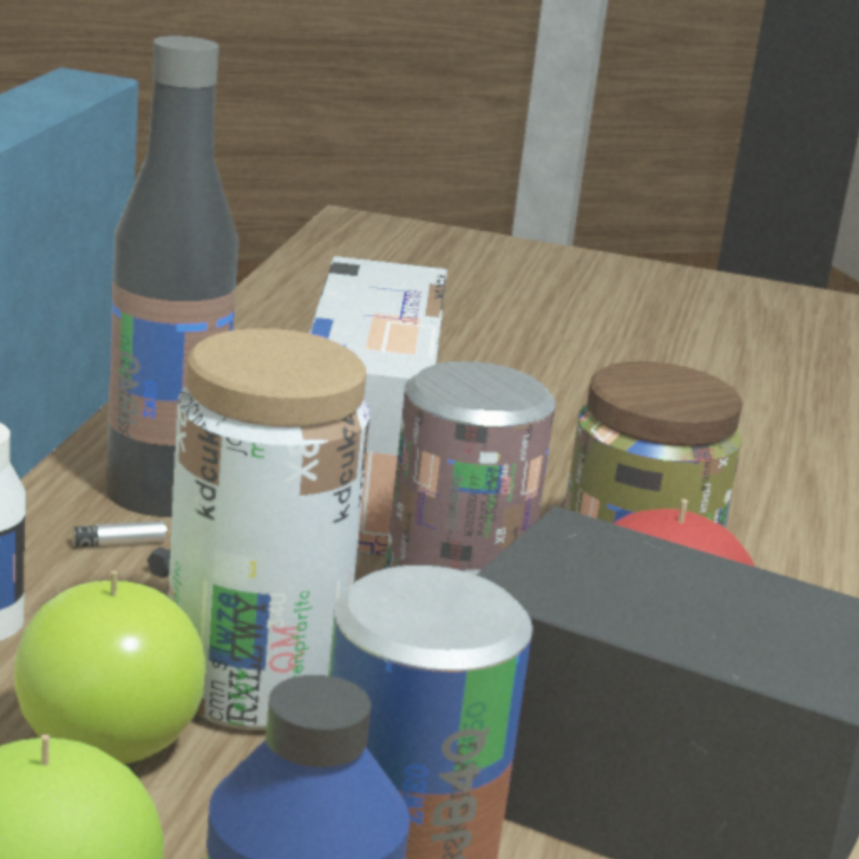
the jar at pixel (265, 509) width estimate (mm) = 73
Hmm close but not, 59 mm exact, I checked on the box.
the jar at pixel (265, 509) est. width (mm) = 59
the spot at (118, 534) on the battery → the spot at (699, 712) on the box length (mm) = 273
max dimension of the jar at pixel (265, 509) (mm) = 131
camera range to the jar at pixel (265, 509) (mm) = 562
